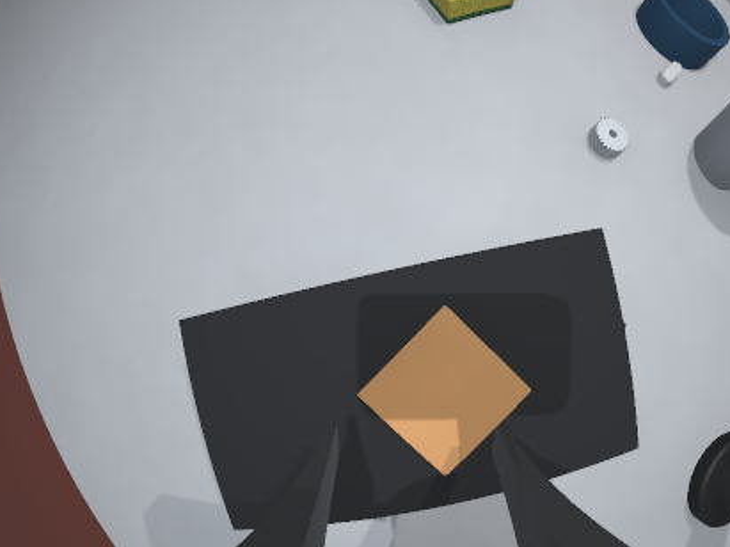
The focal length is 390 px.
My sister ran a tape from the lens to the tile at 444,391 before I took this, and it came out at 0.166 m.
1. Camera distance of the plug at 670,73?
0.232 m.
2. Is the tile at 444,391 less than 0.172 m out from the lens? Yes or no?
Yes.
